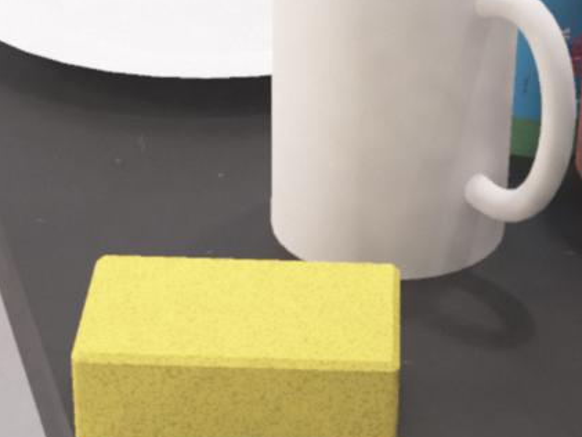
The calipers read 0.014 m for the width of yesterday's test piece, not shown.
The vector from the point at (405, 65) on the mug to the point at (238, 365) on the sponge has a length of 0.125 m.
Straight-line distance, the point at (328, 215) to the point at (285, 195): 0.02 m.
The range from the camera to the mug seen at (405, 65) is 0.622 m.
